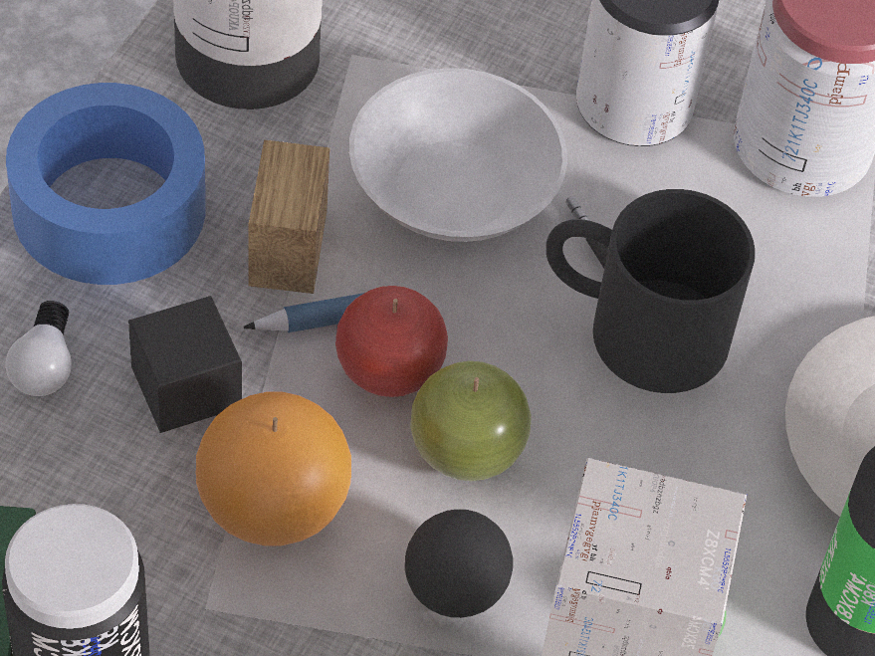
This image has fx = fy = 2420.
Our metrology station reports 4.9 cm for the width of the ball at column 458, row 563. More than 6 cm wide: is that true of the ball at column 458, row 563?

no

